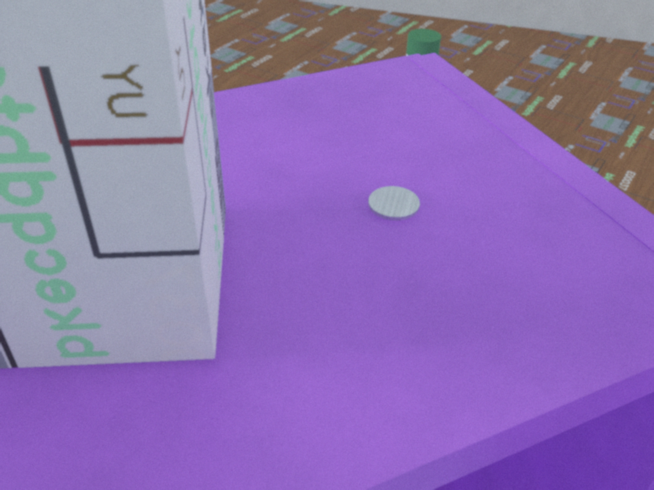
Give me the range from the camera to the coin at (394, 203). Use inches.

9.6 inches.

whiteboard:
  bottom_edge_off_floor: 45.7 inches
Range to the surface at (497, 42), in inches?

105.6 inches.

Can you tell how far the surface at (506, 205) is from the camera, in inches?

9.8 inches.

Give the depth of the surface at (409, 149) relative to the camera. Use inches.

10.9 inches.

